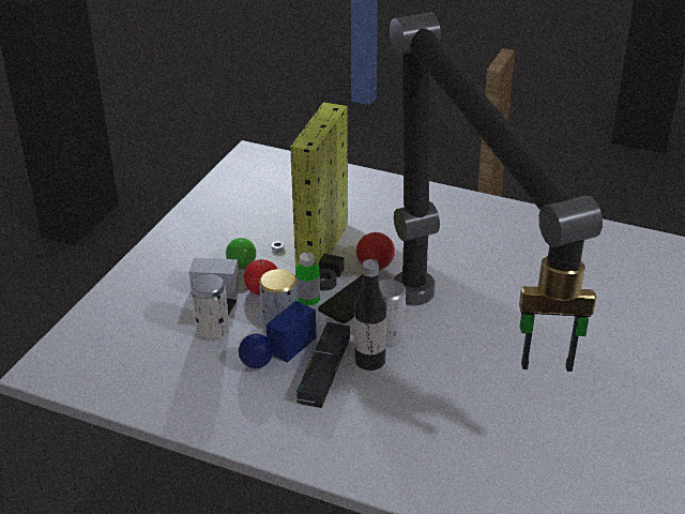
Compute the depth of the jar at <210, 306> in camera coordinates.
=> About 6.8 ft
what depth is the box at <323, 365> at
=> About 6.6 ft
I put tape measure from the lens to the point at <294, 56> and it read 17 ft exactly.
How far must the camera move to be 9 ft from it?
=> 8 ft
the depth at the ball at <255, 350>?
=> About 6.7 ft
